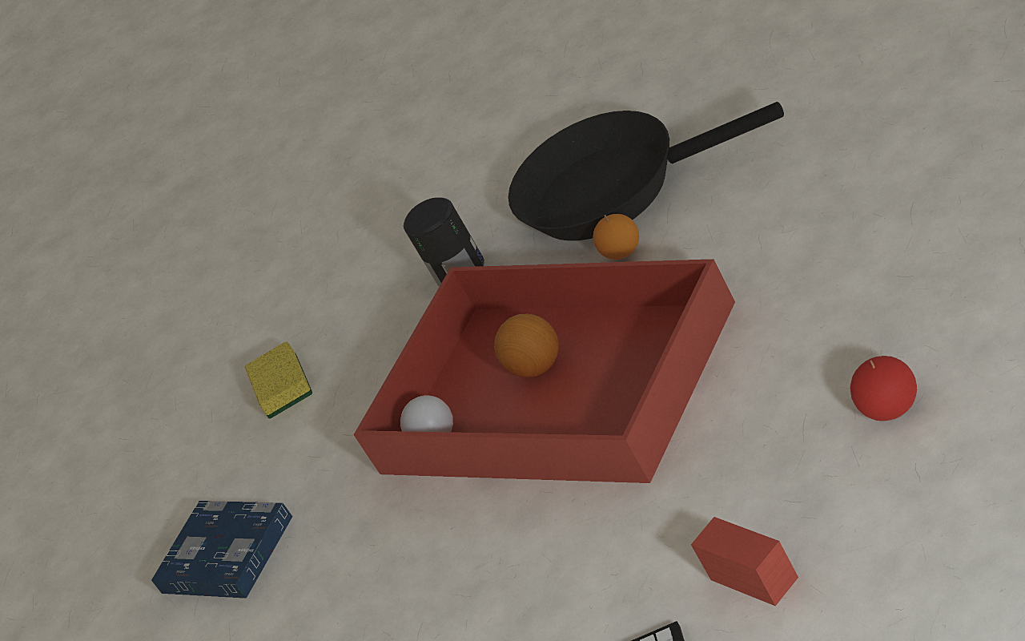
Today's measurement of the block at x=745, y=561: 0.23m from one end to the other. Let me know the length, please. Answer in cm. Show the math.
Actual span = 23.0 cm (from the question)
So the length is 23.0 cm.
